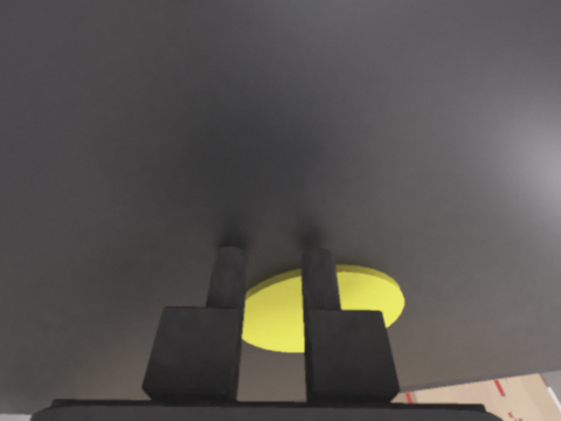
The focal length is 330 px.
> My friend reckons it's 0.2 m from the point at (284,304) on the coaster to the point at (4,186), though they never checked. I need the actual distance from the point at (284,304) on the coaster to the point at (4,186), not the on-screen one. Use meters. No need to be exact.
~0.12 m.
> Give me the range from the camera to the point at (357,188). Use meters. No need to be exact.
~0.12 m.
